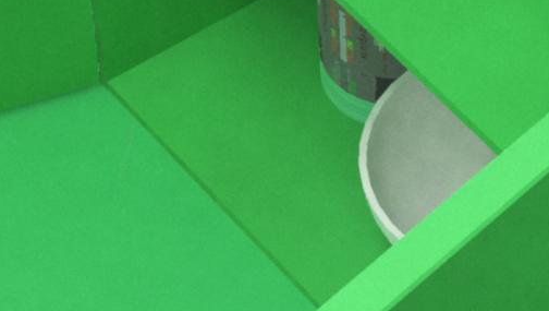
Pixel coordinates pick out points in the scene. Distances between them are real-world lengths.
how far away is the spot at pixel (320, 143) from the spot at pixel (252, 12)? 0.3 feet
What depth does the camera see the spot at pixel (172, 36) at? 4.9 feet
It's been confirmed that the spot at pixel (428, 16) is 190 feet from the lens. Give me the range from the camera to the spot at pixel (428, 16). 190 feet can't be right. It looks like about 4.1 feet.
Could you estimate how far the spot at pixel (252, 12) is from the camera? 5 feet
